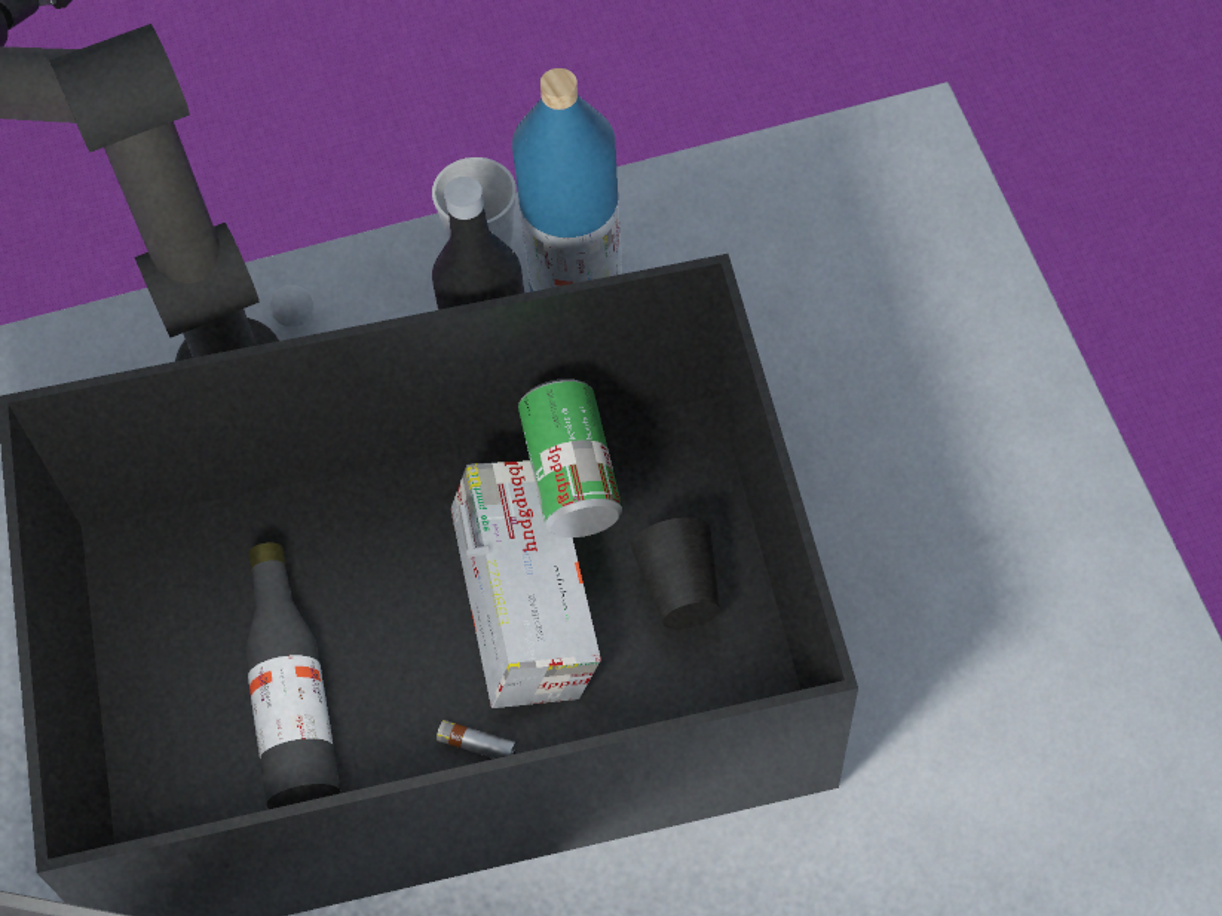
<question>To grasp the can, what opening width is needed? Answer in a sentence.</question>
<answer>It measures about 0.06 m.</answer>
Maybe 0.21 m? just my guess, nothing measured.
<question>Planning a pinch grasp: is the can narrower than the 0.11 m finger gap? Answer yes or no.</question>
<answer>Yes</answer>
